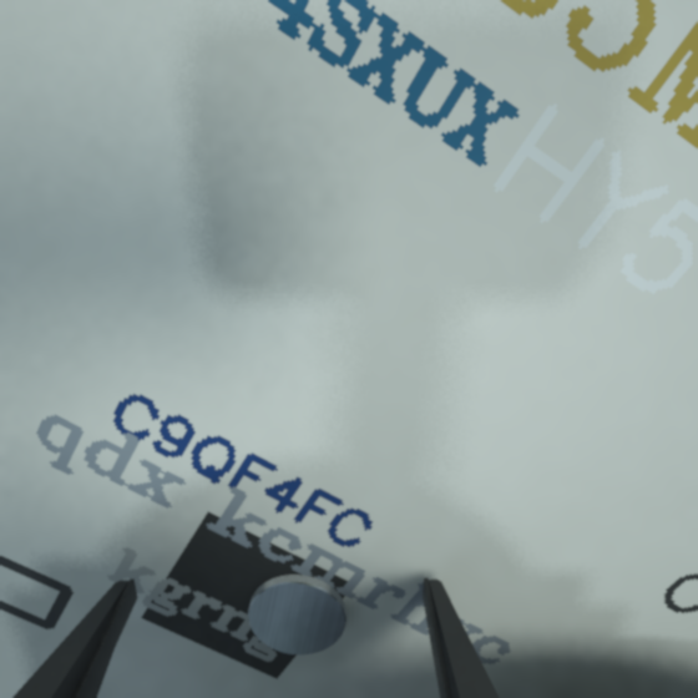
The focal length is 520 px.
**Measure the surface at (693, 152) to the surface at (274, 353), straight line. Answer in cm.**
6.2 cm

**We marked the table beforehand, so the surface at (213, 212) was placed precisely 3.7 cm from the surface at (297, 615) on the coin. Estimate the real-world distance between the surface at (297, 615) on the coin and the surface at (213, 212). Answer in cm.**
3.7 cm

